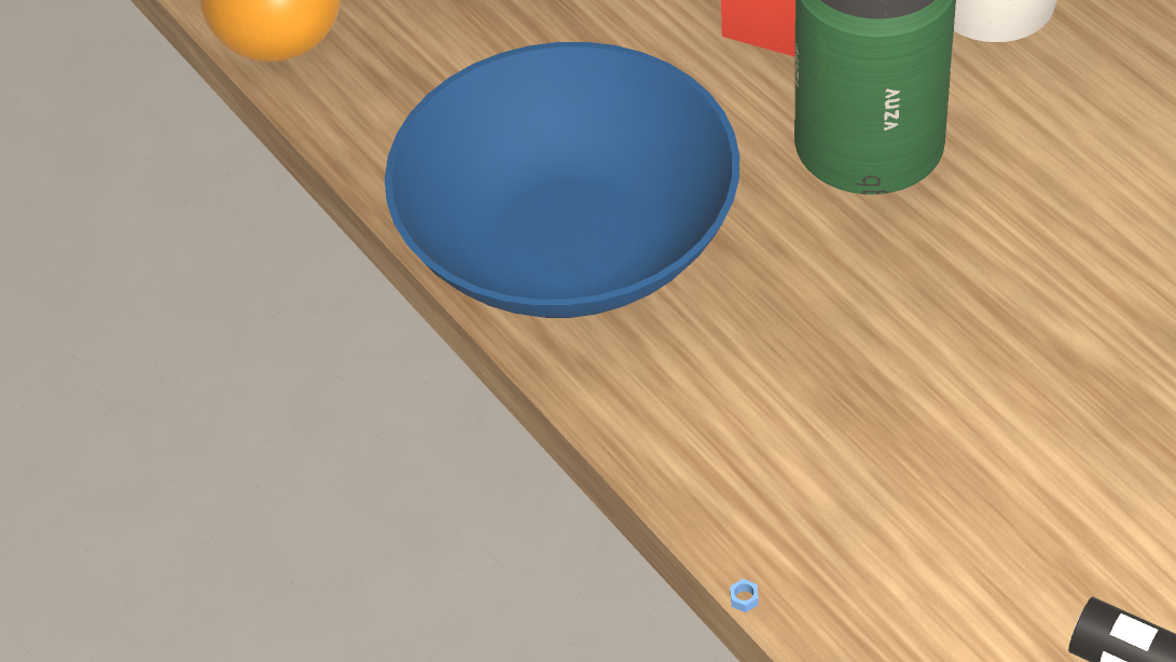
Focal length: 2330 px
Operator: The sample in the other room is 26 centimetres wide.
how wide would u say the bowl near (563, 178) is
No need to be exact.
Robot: ~14 centimetres
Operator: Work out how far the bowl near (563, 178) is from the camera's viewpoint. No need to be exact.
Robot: ~96 centimetres
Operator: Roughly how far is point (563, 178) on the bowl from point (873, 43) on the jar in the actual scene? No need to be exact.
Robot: ~15 centimetres
